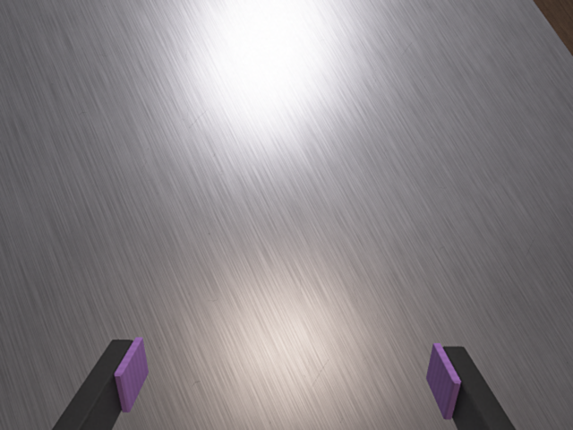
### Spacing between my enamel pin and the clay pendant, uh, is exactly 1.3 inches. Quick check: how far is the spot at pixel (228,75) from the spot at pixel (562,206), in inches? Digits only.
9.8

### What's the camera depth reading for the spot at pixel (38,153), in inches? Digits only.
7.8

